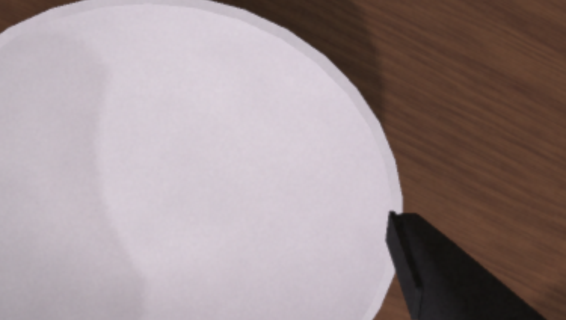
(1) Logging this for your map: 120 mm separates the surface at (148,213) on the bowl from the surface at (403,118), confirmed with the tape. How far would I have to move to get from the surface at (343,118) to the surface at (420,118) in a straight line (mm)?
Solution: About 58 mm.
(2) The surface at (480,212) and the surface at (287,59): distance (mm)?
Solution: About 134 mm.
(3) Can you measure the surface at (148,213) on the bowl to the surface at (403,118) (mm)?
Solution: 120 mm.
